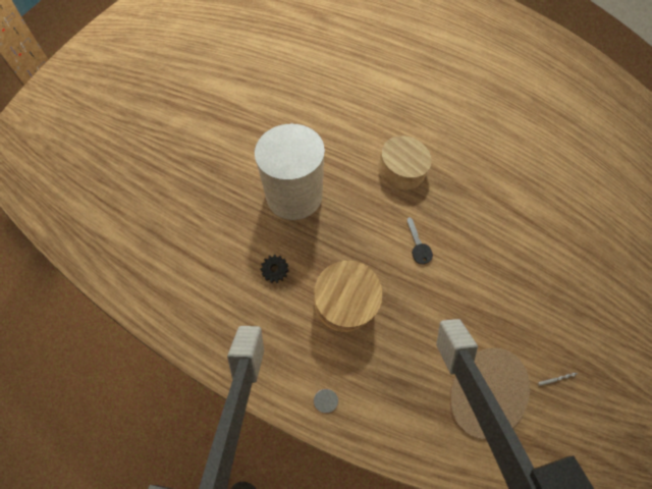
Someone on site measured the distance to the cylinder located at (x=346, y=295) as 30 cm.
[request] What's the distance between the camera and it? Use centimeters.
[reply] The answer is 30 cm.
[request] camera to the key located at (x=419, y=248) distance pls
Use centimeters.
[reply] Depth: 36.1 cm.
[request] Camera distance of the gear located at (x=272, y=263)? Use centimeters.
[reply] 34.6 cm.
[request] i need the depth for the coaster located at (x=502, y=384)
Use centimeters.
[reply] 30.7 cm.
